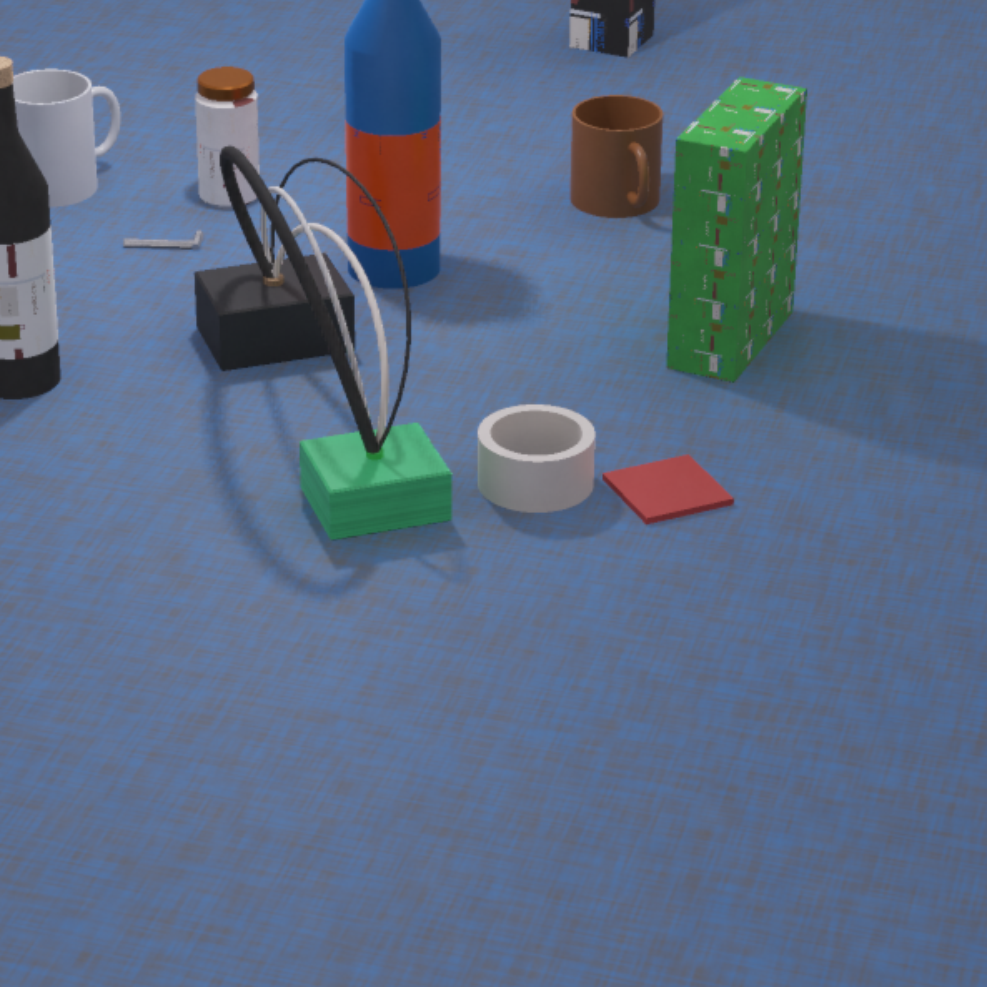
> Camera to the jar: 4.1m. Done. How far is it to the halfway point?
2.05m
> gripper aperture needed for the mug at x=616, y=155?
0.12m
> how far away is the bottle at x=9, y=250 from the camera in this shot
3.61m
